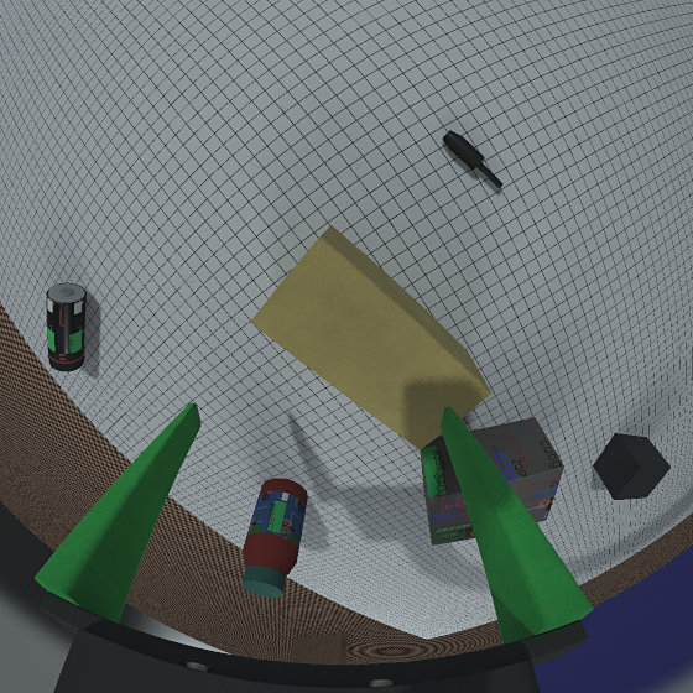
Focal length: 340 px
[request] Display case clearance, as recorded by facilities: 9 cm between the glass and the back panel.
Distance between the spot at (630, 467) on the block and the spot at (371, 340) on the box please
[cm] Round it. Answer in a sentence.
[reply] The direct distance between the spot at (630, 467) on the block and the spot at (371, 340) on the box works out to 26 cm.
